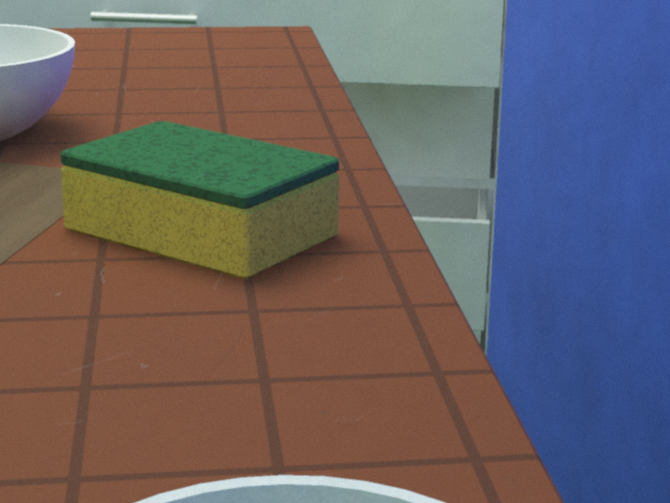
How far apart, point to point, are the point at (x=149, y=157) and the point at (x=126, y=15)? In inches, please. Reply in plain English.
Somewhere around 38 inches.
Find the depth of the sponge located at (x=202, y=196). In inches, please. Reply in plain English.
Its depth is about 21 inches.
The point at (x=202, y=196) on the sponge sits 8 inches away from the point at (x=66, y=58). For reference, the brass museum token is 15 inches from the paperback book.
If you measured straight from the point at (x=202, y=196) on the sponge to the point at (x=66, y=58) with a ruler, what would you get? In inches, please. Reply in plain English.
It comes to 8 inches.
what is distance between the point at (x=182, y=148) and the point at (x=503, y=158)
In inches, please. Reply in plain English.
21 inches
